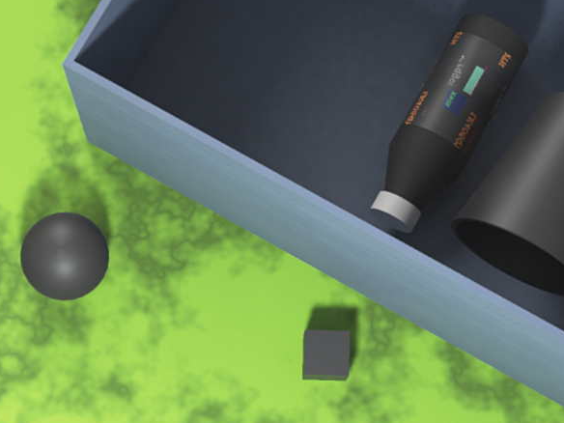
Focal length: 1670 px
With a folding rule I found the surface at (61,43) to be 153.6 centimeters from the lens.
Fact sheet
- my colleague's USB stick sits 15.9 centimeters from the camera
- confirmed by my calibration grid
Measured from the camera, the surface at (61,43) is 153.6 centimeters away.
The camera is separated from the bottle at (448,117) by 145.6 centimeters.
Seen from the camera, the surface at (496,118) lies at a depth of 152.8 centimeters.
